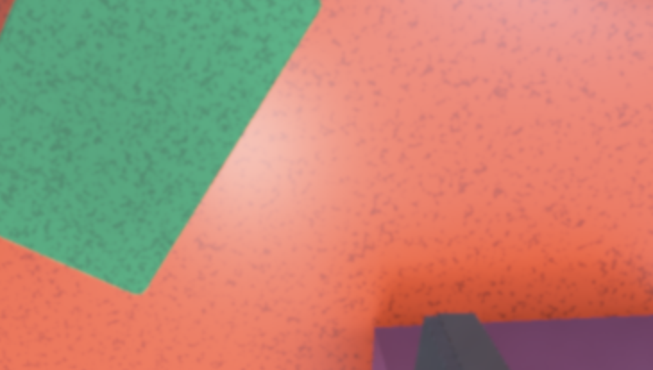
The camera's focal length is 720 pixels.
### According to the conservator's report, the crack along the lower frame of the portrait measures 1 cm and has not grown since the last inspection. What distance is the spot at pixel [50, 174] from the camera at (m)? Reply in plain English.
0.181m.

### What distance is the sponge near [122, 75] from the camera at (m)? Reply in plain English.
Roughly 0.171m from the viewpoint.

